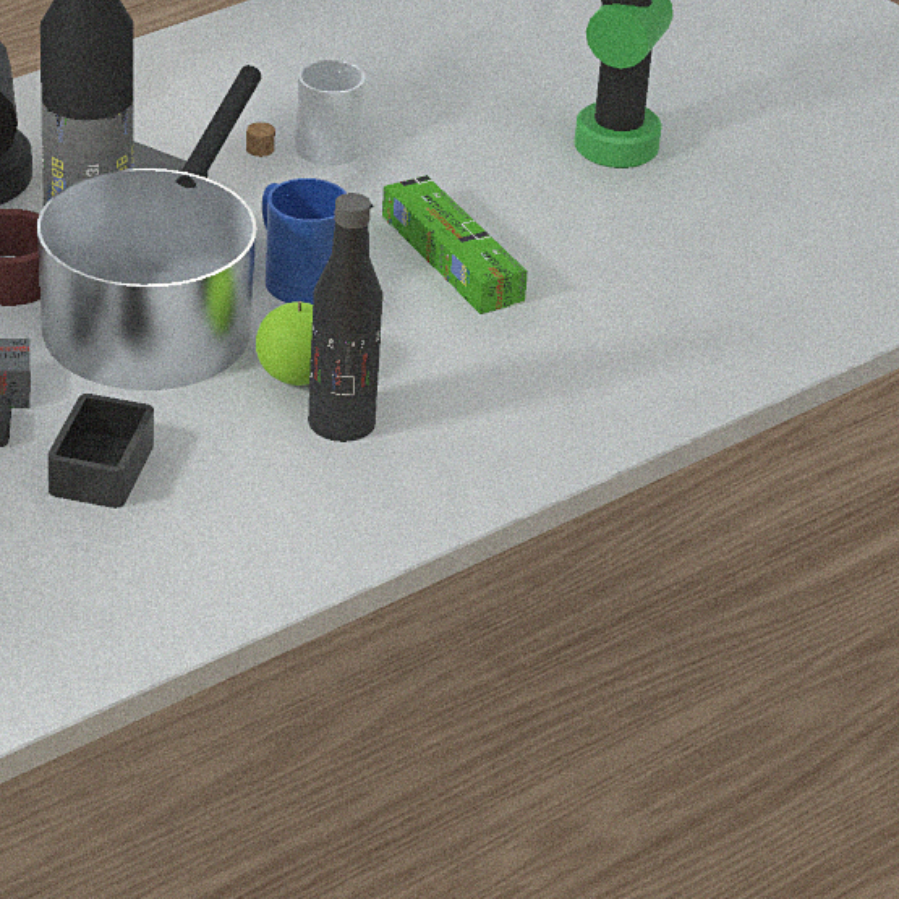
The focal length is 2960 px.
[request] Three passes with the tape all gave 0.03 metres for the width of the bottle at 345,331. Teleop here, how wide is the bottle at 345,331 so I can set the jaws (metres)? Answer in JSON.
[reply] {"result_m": 0.03}
